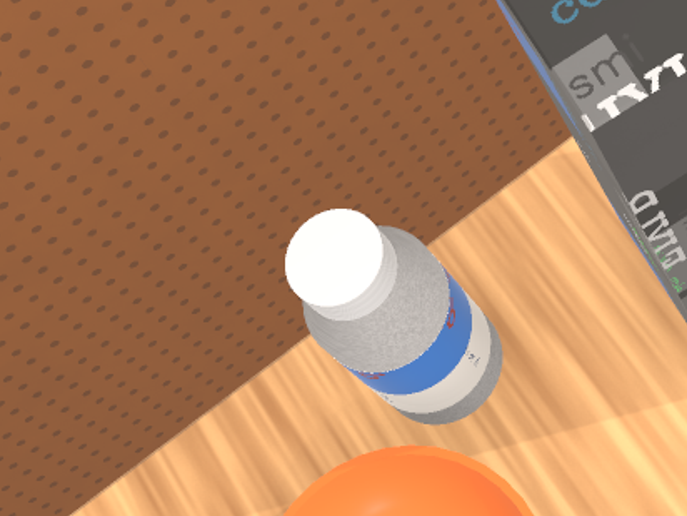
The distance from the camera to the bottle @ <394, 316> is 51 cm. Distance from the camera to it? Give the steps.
Depth = 51.0 cm (your figure)
So the depth is 51.0 cm.
